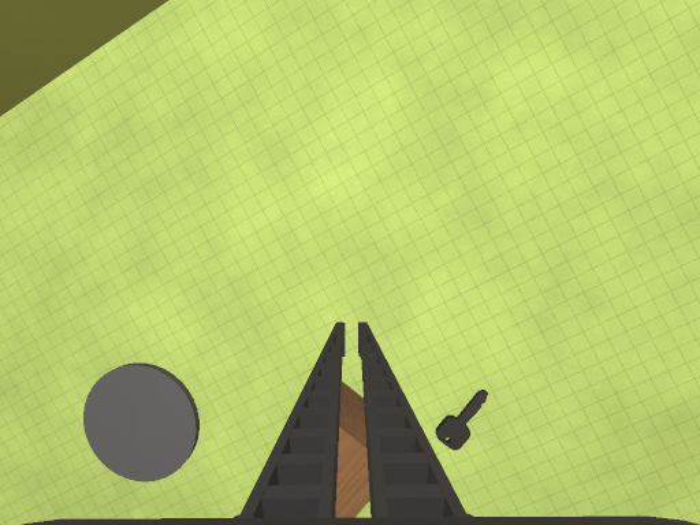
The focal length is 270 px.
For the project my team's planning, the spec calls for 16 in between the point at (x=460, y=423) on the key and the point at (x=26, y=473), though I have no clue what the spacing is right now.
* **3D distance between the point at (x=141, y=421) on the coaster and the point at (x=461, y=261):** 10 in.
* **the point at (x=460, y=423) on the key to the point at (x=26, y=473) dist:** 13 in.
